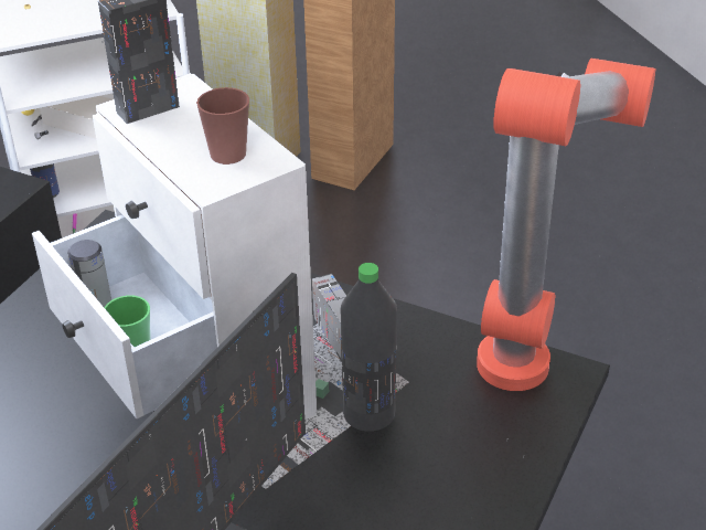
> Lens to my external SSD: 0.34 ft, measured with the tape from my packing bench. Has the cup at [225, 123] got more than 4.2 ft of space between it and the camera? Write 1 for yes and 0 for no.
1
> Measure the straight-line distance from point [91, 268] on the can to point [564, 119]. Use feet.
2.5 ft
